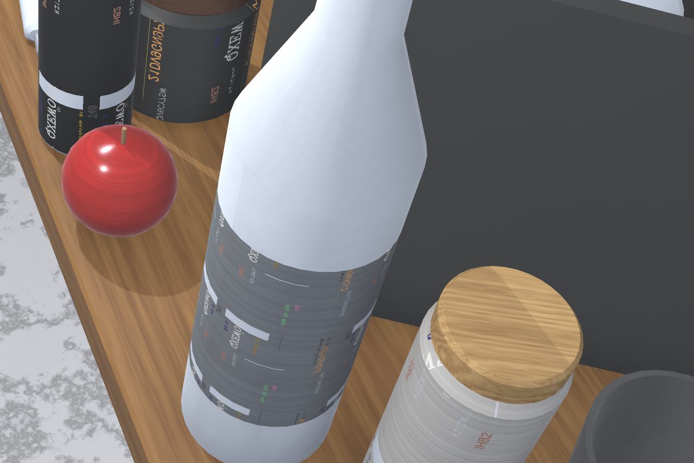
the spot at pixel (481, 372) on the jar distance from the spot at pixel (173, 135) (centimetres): 32
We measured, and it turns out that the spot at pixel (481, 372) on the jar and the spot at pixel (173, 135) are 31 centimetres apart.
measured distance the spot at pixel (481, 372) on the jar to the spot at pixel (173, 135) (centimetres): 31
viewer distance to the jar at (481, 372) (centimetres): 40
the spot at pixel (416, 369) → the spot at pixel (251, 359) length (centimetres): 7
